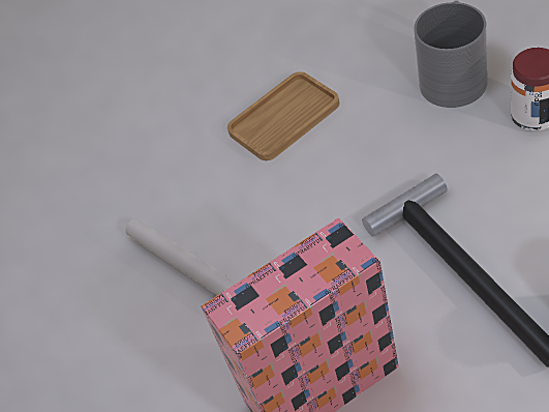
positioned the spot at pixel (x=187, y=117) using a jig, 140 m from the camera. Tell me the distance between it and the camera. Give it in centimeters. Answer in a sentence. Roughly 136.8 cm. The 140 m figure must have the wrong number or unit.
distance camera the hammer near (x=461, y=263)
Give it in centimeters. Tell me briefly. Roughly 109.8 cm.
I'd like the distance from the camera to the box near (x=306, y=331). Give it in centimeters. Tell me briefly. Roughly 90.7 cm from the viewpoint.
